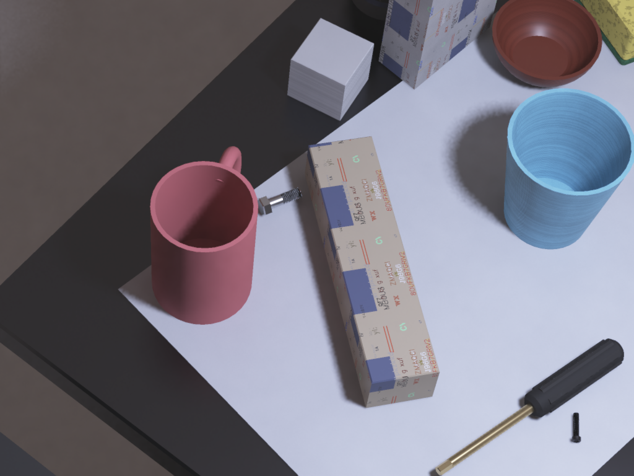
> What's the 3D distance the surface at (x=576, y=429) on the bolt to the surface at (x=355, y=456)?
~5.9 inches
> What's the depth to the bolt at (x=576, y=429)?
~43.9 inches
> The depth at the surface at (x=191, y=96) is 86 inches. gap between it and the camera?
86 inches
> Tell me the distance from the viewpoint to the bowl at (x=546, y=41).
~50.3 inches
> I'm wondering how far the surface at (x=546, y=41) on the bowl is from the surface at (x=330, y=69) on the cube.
~7.3 inches
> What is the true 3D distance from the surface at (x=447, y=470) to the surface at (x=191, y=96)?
~46.4 inches
